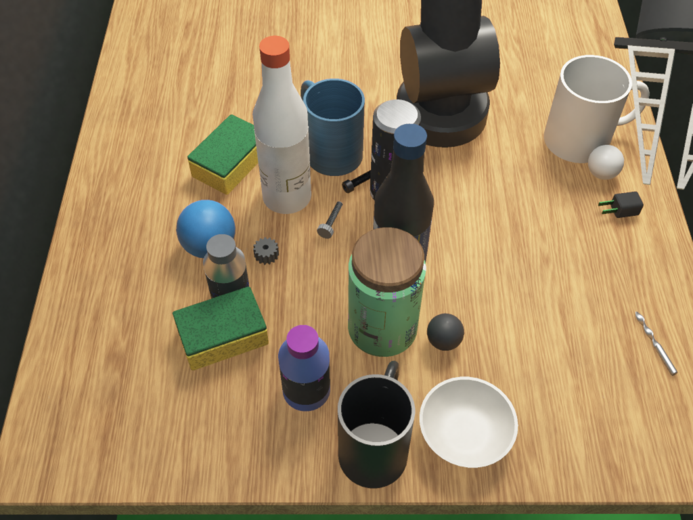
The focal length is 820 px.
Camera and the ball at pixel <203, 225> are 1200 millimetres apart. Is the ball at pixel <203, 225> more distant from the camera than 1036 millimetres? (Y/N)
Y
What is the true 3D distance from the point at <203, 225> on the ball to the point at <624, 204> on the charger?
654 millimetres
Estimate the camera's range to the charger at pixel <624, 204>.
1294 millimetres
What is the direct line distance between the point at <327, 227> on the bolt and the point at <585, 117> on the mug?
446 millimetres
